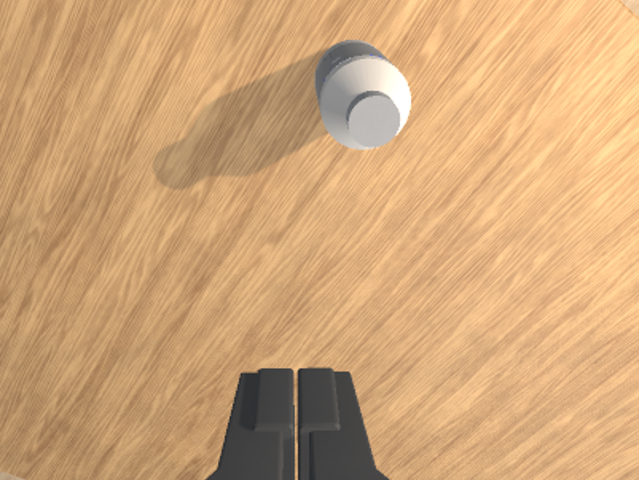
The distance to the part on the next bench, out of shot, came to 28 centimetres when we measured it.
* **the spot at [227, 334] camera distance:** 51 centimetres.
